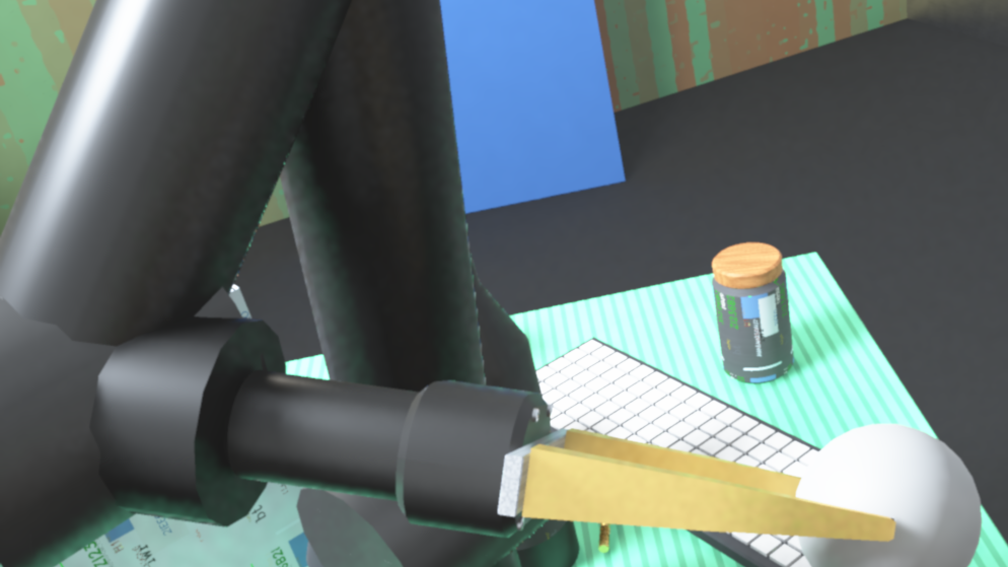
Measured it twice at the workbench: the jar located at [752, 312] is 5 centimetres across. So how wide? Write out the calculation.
Actual span ≈ 5.0 cm (from the question)
There's nothing to calculate: the width is 5.0 cm.
